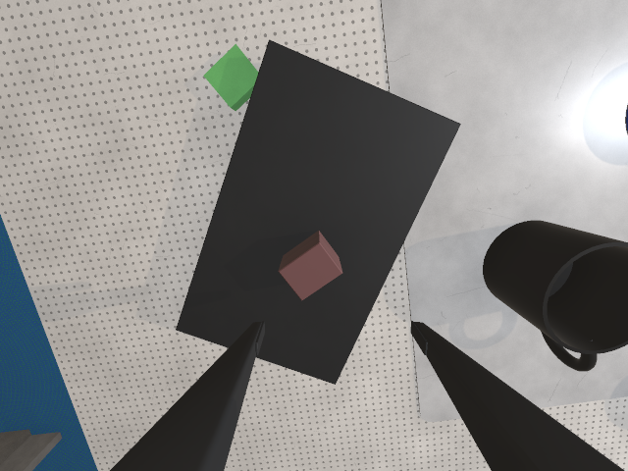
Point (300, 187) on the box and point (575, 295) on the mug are 0.27 meters apart.
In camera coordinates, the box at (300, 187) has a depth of 0.23 meters.
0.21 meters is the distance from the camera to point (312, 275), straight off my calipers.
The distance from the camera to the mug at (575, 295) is 0.28 meters.
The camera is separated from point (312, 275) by 0.21 meters.
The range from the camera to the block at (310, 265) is 0.21 meters.
